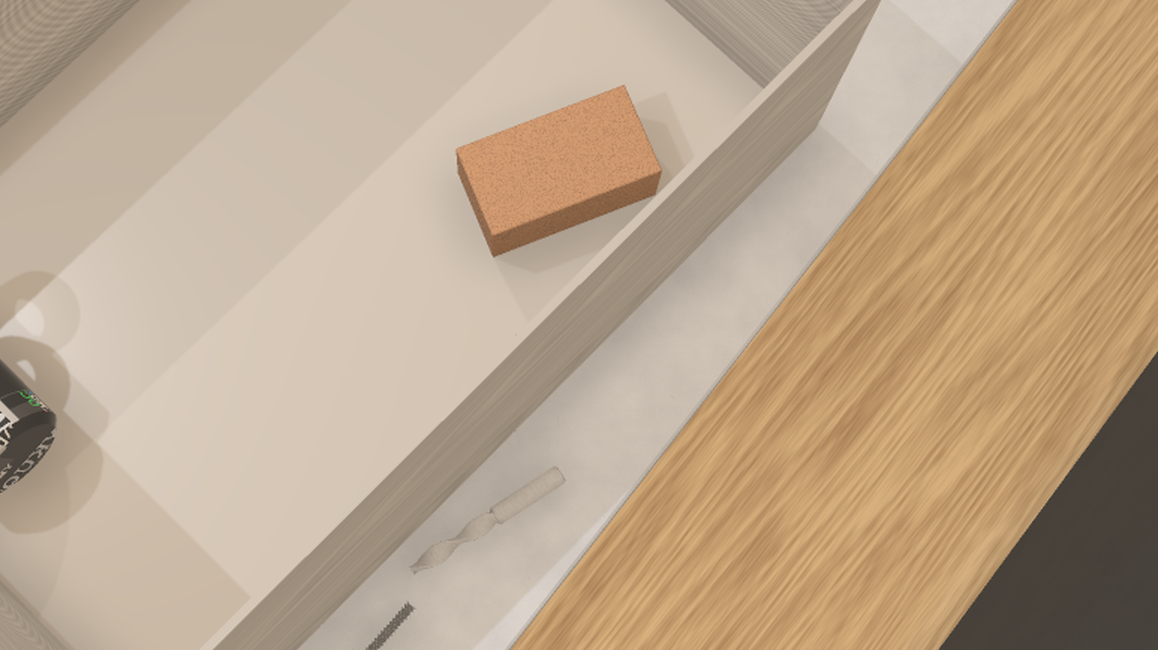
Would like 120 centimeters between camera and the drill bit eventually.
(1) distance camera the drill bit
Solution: Approximately 98.5 centimeters
